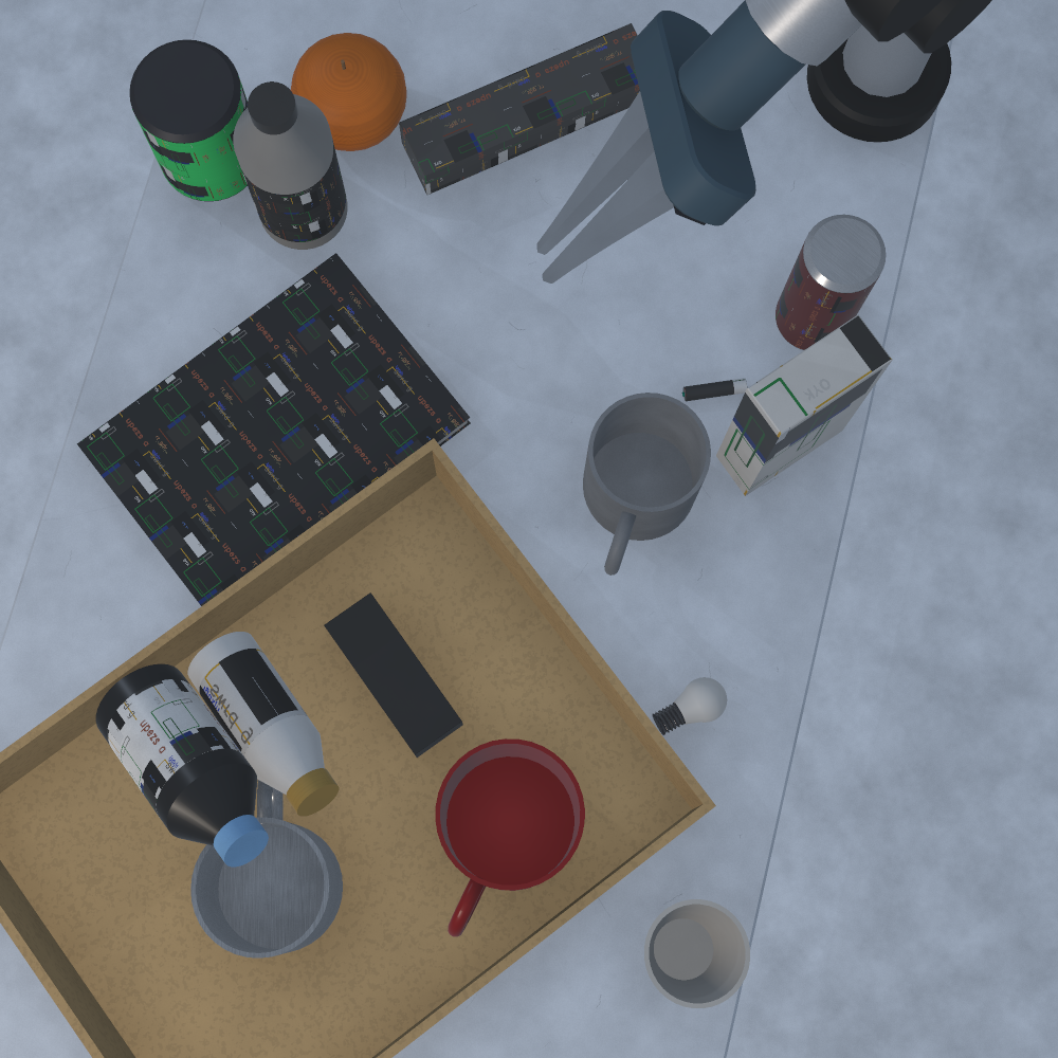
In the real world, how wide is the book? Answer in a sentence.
Edge to edge, the book spans 5.8 inches.

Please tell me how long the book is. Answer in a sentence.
The overall length of the book works out to 8.8 inches.

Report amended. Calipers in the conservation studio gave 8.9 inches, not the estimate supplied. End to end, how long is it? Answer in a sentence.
The longest visible dimension of the book is 8.9 inches.

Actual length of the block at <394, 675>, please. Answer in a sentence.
The span of the block at <394, 675> along its longest direction is 4.3 inches.

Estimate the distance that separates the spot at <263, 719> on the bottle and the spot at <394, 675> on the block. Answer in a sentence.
The straight-line distance between the spot at <263, 719> on the bottle and the spot at <394, 675> on the block is 4.6 inches.

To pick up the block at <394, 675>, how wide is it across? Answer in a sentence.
Edge to edge, the block at <394, 675> spans 1.5 inches.

